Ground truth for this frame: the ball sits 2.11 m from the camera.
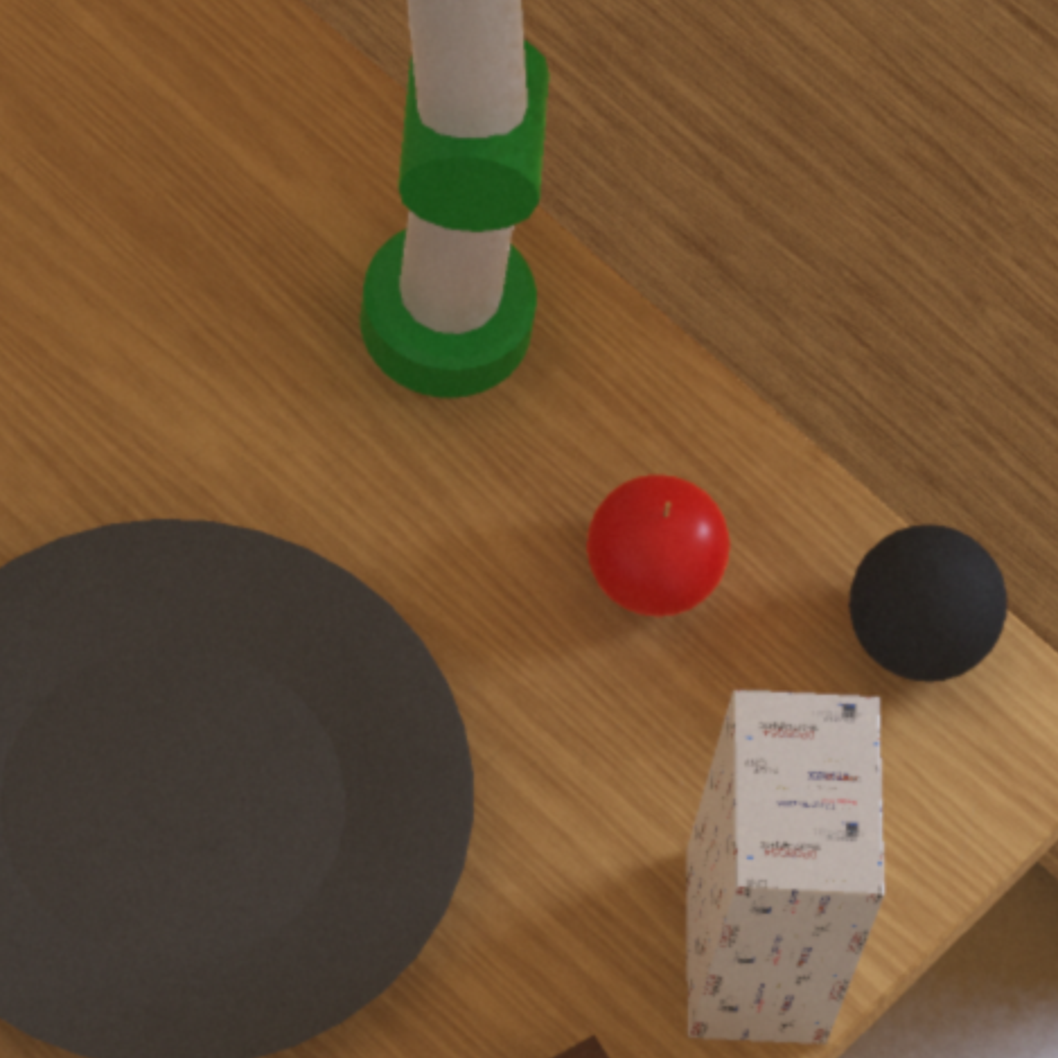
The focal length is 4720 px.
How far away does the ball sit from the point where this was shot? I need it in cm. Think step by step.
Distance ≈ 211.0 cm (given)
So the depth is 211.0 cm.
